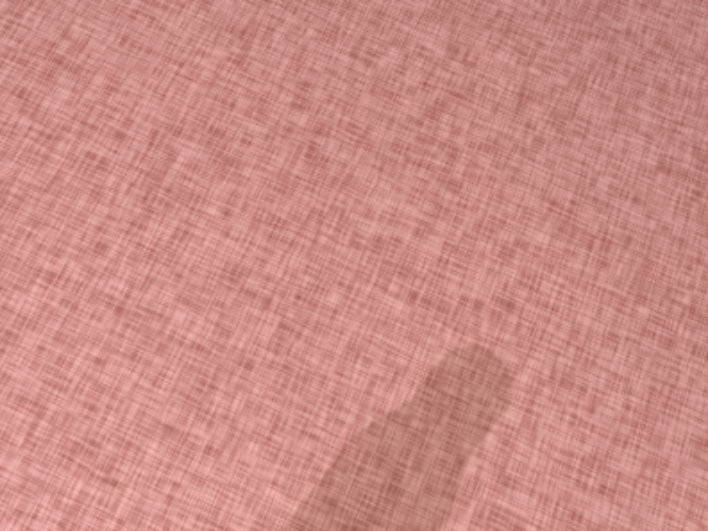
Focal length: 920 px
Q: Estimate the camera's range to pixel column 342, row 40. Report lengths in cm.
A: 49 centimetres.
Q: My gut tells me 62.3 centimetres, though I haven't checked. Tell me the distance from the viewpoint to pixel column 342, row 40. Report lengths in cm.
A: About 49 centimetres.
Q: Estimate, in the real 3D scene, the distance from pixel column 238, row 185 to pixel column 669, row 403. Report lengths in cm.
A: They're about 23 centimetres apart.
